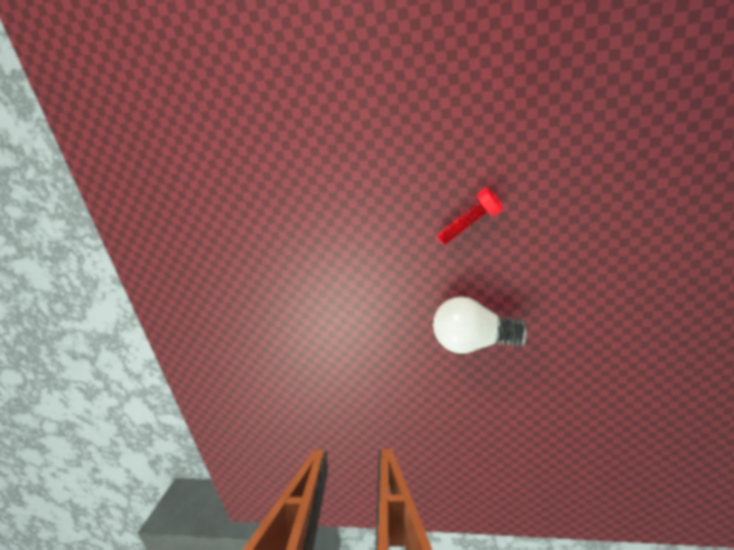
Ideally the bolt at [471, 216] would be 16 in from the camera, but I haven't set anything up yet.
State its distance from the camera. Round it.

15 in

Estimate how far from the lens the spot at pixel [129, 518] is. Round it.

76 in

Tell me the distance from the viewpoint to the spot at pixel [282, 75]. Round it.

15 in

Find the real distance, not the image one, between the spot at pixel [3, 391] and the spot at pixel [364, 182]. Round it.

74 in

